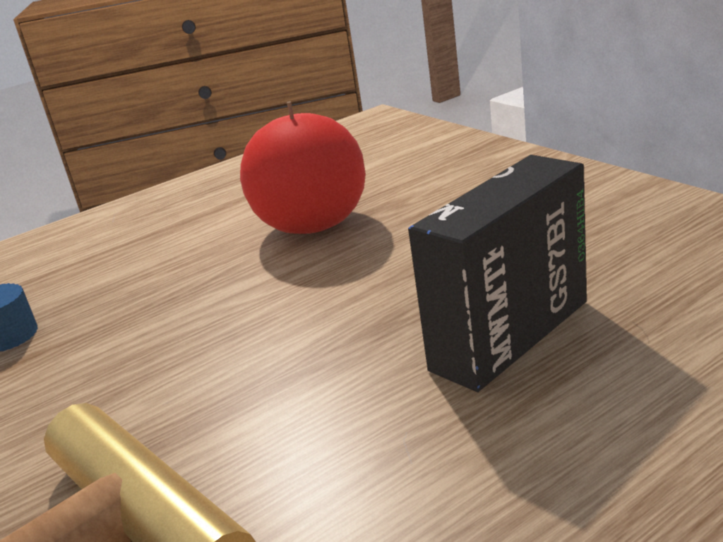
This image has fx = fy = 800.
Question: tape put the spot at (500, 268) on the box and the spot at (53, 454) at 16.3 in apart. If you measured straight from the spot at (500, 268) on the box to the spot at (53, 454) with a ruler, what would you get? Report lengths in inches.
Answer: 16.3 in

